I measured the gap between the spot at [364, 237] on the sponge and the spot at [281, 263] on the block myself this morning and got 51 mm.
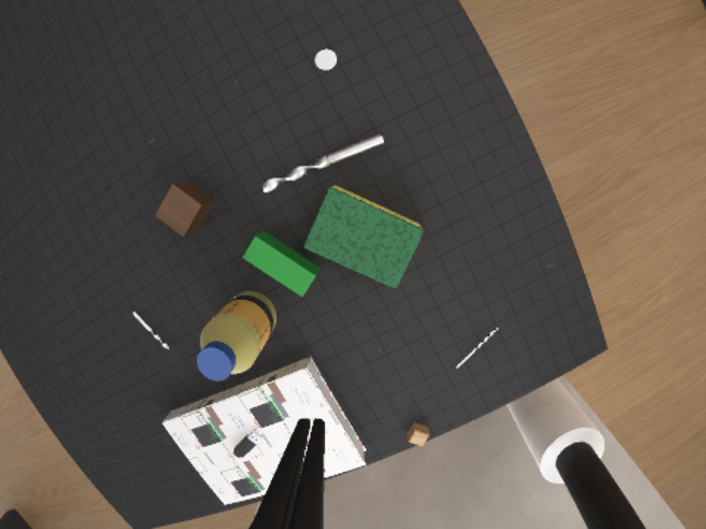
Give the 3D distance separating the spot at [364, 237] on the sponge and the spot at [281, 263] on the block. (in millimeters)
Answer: Between the spot at [364, 237] on the sponge and the spot at [281, 263] on the block, the distance is 51 mm.
